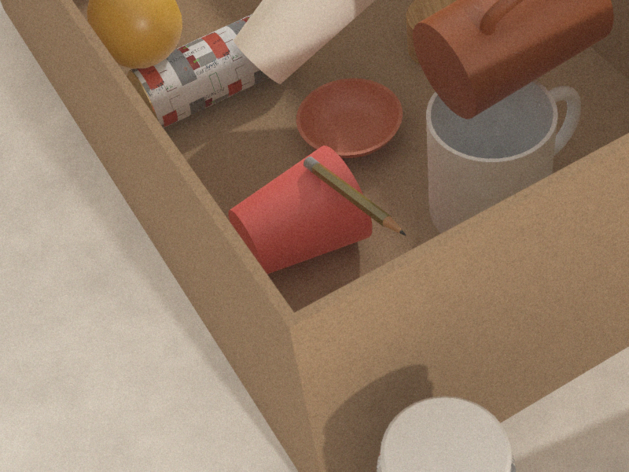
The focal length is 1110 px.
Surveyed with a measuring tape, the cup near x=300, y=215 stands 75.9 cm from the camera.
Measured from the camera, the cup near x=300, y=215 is 75.9 cm away.
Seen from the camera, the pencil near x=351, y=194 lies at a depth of 73.1 cm.
